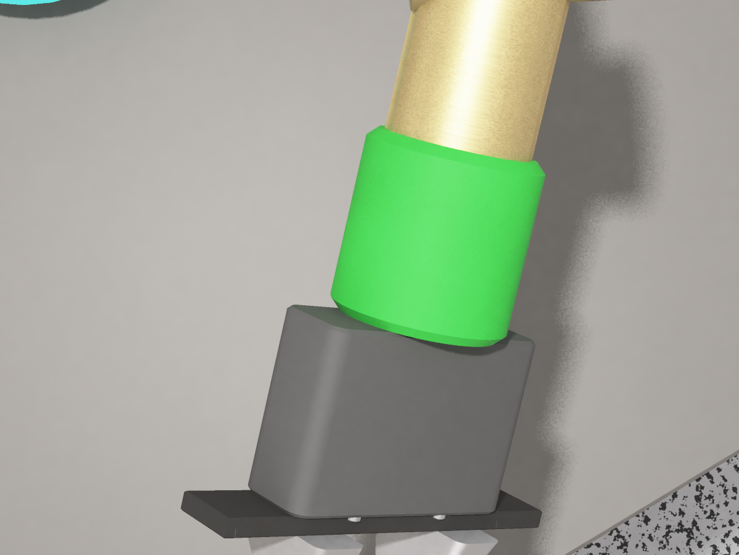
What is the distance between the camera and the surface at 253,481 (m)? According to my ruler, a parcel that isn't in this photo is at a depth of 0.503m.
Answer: 0.501m
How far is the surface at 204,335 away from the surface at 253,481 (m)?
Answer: 0.369m
